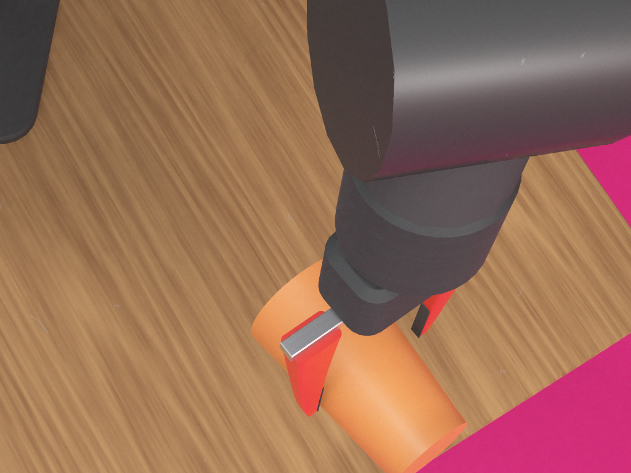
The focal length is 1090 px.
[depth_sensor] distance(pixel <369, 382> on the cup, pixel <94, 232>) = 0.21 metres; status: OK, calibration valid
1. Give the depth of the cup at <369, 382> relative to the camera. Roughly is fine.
about 0.45 metres
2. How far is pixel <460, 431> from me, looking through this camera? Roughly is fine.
about 0.47 metres
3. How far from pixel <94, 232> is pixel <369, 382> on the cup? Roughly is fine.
0.21 metres
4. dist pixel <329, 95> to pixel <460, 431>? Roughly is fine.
about 0.23 metres
